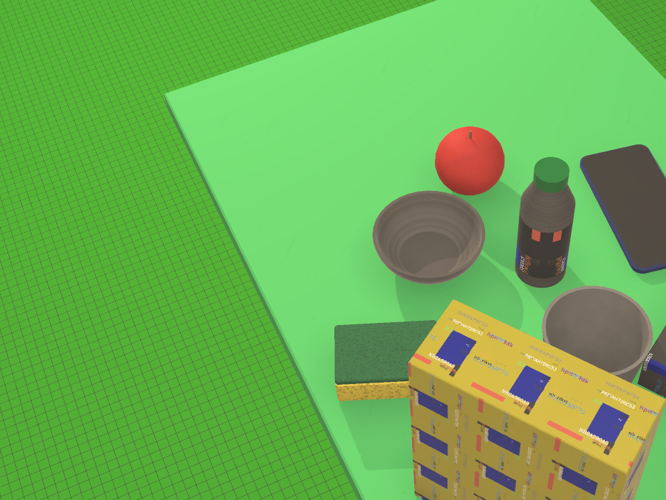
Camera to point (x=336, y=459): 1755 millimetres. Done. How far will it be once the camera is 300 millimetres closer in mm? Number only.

1455

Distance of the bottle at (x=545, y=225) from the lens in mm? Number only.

916

